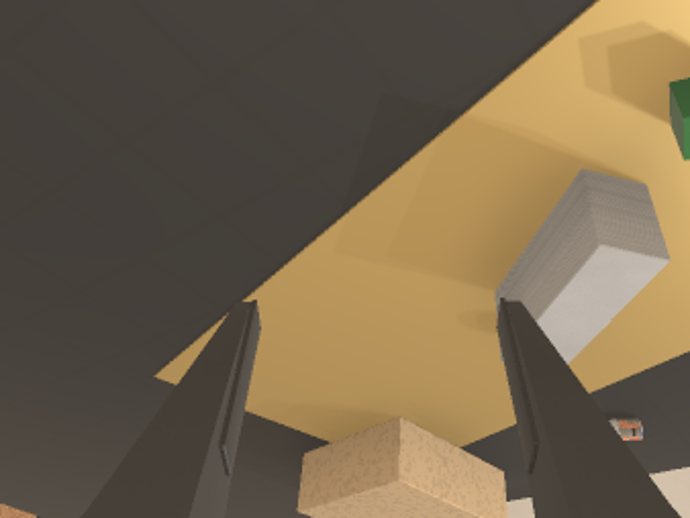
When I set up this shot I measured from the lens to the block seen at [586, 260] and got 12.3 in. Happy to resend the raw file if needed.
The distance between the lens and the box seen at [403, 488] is 21.5 in.
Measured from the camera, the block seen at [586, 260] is 12.3 in away.
